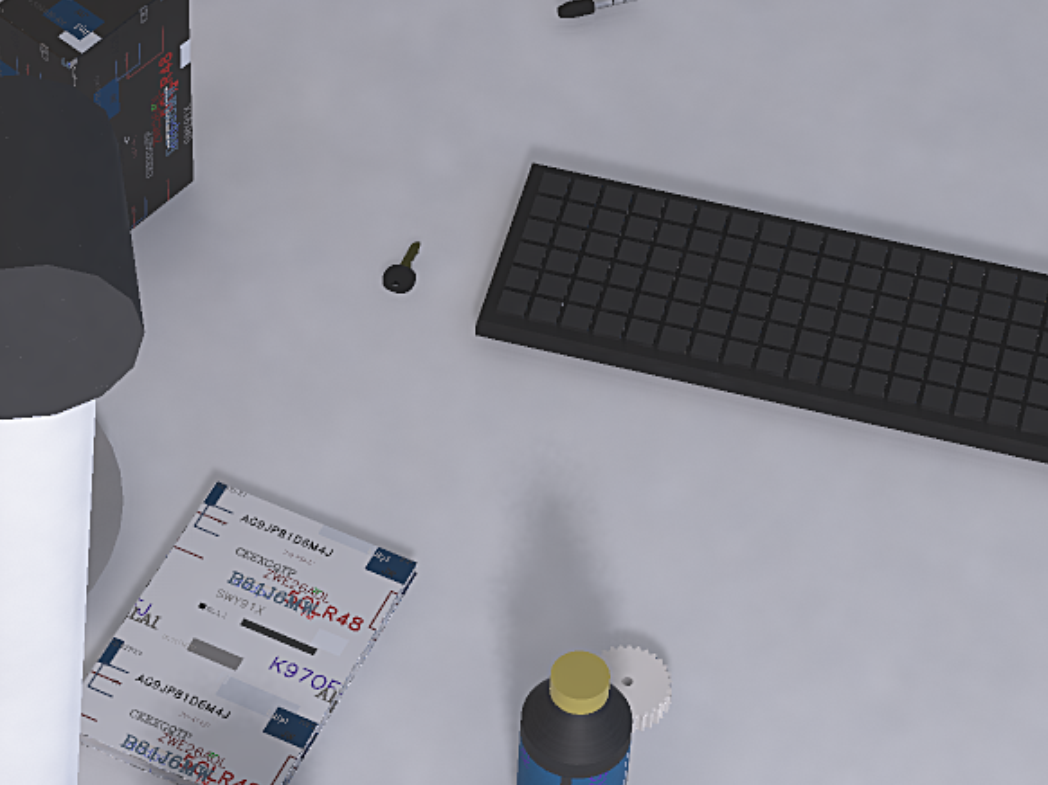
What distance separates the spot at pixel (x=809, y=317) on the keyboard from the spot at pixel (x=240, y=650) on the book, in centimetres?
About 40 cm
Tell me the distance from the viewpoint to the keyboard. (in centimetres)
About 251 cm
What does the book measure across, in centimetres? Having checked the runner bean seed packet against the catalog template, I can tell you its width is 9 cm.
About 13 cm
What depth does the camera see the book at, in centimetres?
About 236 cm
